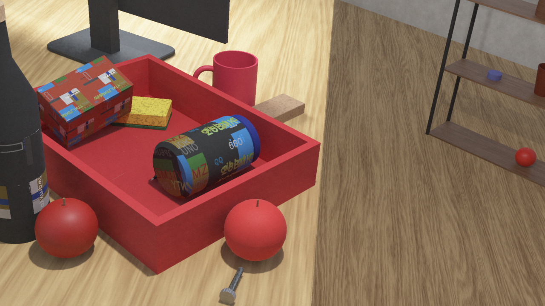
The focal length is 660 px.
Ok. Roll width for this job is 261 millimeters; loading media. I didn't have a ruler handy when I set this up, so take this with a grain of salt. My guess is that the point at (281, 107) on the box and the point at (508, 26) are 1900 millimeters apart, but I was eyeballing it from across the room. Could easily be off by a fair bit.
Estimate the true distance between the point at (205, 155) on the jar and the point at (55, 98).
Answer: 256 millimeters.
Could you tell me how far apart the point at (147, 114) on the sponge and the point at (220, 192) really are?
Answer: 308 millimeters.
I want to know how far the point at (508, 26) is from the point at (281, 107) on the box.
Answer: 2588 millimeters.
